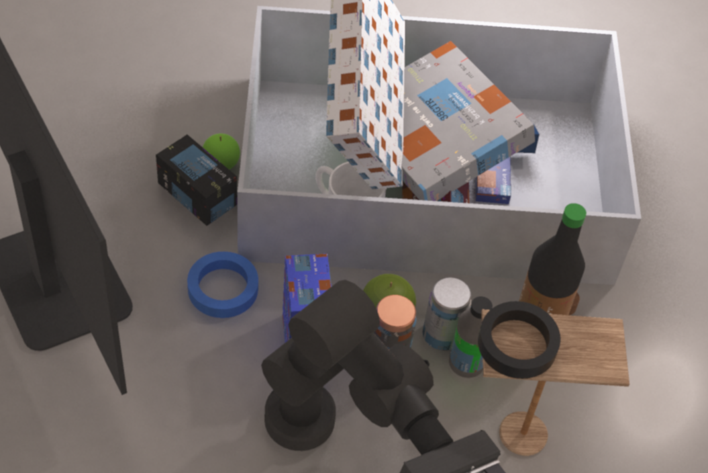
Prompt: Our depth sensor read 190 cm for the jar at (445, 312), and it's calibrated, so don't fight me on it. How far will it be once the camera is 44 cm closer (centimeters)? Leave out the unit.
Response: 146

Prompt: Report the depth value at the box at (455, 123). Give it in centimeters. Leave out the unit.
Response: 207

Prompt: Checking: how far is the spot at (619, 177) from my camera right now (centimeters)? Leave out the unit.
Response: 207

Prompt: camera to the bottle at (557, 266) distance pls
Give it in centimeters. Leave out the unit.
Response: 183

